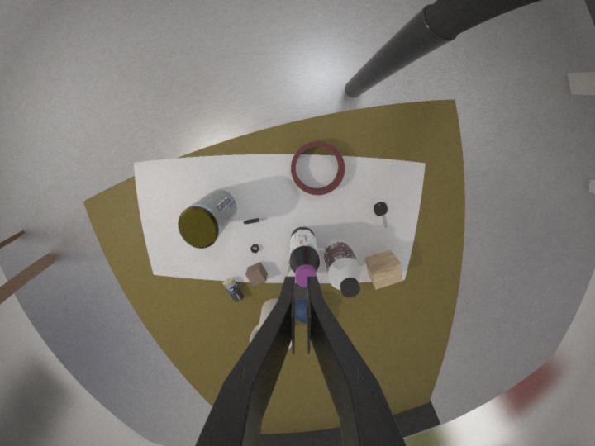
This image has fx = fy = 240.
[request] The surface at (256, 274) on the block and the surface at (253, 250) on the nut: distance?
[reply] Around 4.8 cm
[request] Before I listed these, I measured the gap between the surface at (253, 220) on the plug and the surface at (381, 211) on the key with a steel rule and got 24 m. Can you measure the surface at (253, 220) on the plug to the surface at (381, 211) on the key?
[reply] Roughly 24.5 cm. The 24 m figure must have the wrong number or unit.
